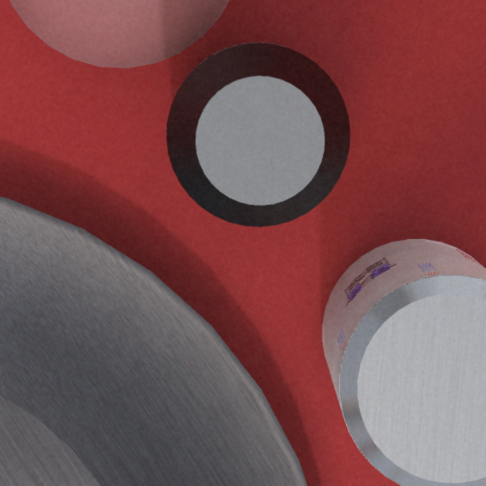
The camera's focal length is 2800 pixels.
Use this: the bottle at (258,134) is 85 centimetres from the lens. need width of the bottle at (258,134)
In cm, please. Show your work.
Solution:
Depth = 85.0 cm (from the question)
Edge pixels: (181, 83), (334, 185)
Span in pixels = sqrt((334 - 181)**2 + (185 - 83)**2) = 184 px
Physical span = depth * span in pixels / focal length = 85.0 * 184 / 2800 = 5.6 cm
